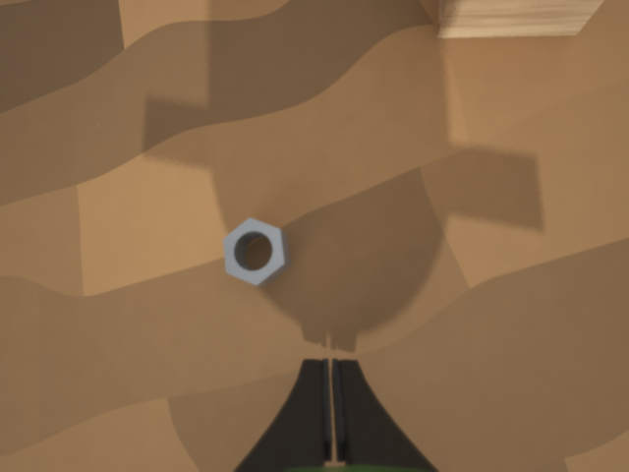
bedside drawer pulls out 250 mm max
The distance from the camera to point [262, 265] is 117 mm.
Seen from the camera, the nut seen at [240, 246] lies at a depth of 113 mm.
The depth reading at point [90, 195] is 132 mm.
